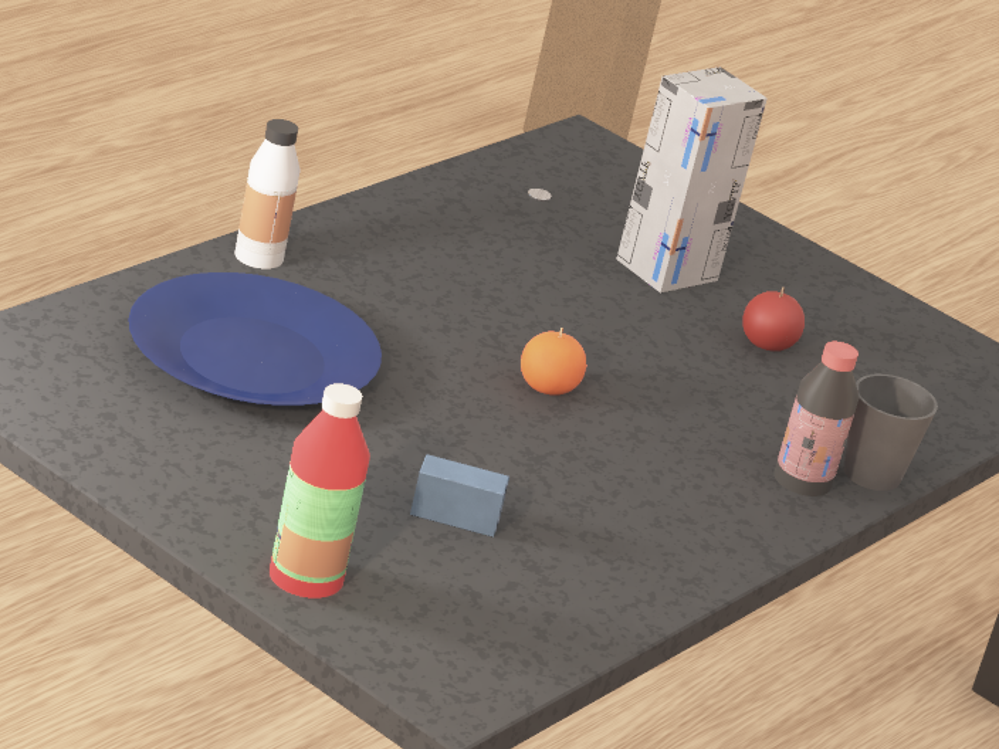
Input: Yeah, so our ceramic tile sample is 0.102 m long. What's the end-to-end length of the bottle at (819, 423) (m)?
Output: Probably 0.14 metres.
